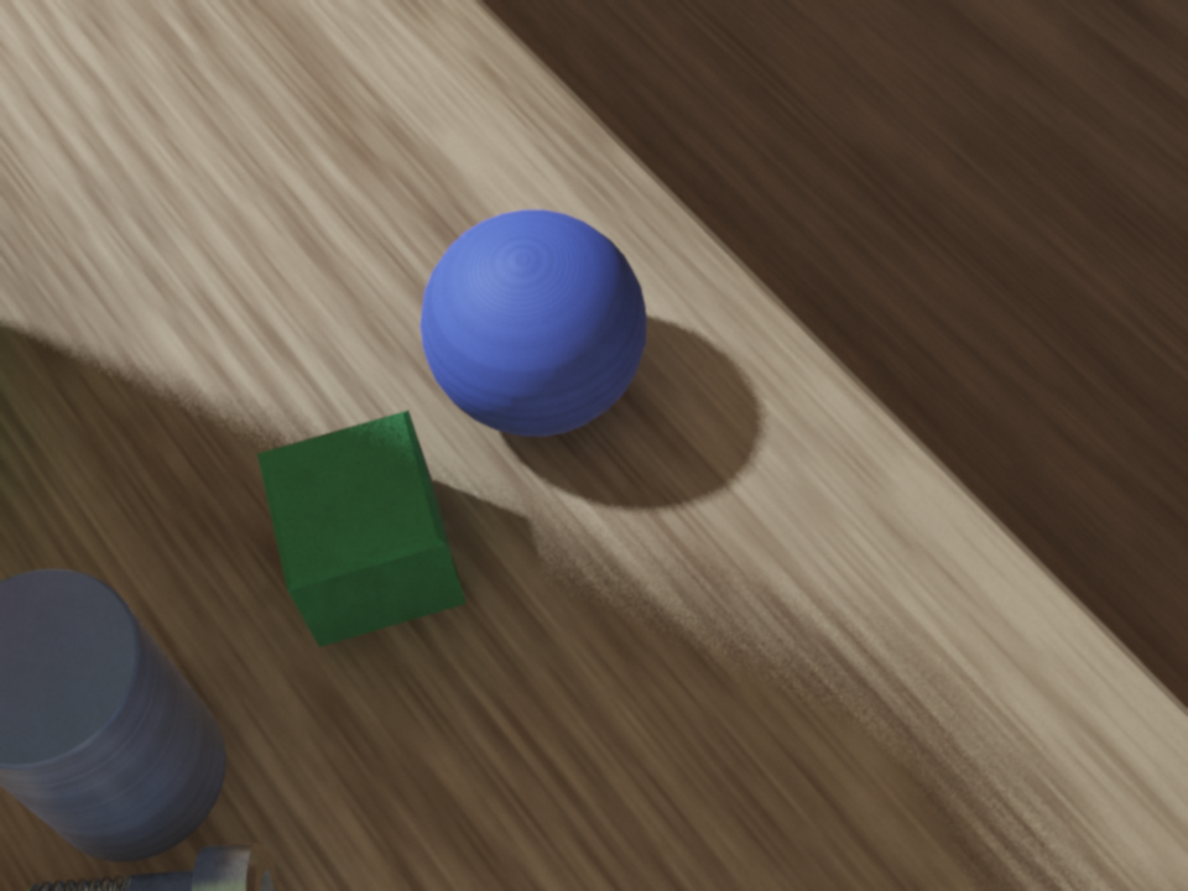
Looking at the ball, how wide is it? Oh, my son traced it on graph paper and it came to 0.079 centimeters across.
It looks closer to 3.9 centimeters, so I'd double-check that 0.079 centimeters.
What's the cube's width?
It measures about 2.7 centimeters.
